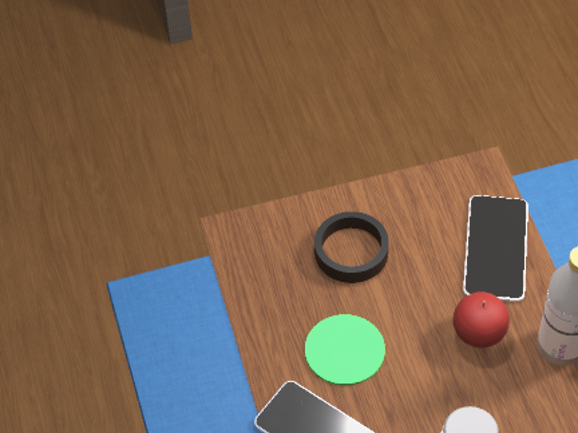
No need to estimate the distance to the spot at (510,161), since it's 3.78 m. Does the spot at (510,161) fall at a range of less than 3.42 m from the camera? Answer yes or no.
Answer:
no
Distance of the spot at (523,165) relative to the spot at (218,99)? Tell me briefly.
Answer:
0.86 m
